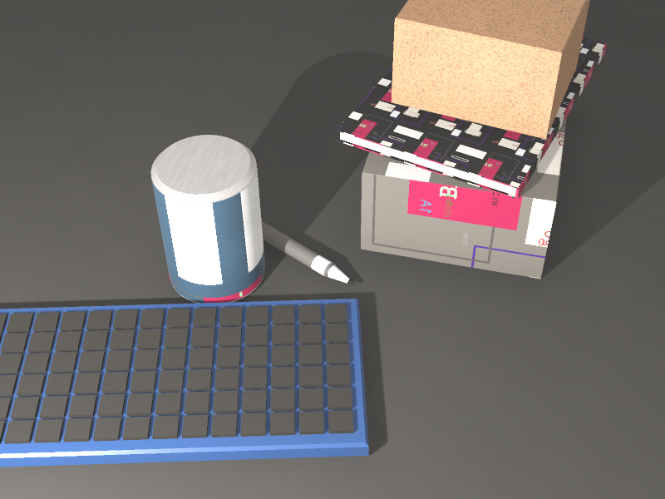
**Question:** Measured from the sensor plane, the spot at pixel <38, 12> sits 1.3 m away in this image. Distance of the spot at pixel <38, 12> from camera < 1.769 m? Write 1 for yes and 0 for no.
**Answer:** 1

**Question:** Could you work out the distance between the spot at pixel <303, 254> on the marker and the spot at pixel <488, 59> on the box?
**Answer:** 0.257 m.

